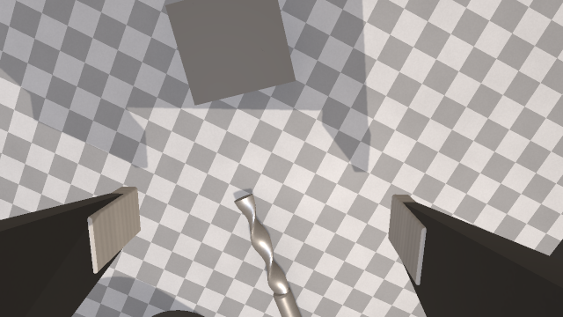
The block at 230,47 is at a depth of 5.2 inches.
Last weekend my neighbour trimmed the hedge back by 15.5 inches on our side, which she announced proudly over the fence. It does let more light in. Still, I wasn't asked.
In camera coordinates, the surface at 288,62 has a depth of 5.2 inches.
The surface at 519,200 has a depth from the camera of 6.6 inches.
